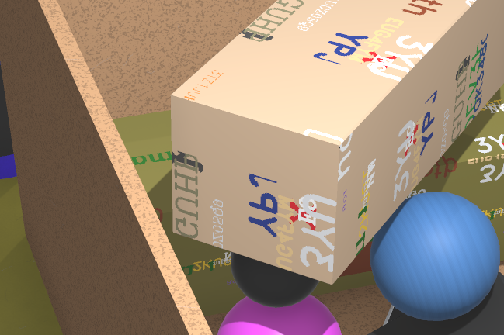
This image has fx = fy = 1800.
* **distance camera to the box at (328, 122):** 69 centimeters
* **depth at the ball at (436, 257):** 76 centimeters
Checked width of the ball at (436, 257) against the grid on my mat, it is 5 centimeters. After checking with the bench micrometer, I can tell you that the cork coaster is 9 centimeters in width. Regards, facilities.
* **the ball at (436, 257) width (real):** 5 centimeters
